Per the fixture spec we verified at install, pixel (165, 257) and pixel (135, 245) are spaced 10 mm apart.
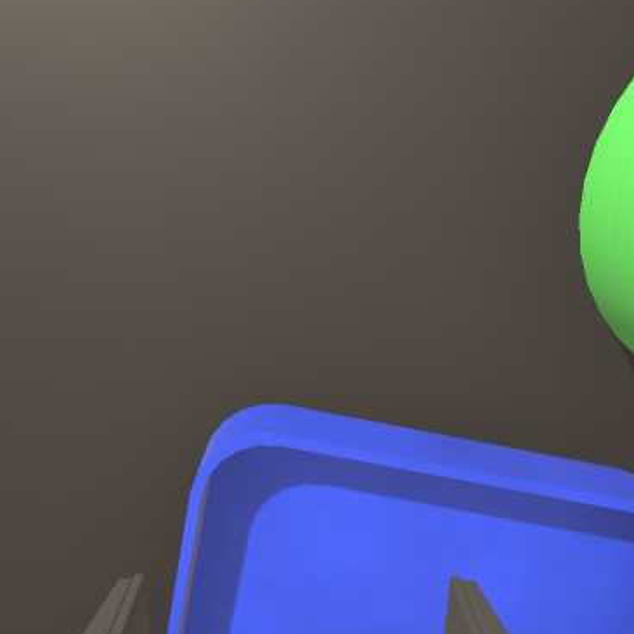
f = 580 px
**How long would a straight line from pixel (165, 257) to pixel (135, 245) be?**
10 mm.

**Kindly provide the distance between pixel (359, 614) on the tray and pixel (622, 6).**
218 mm.

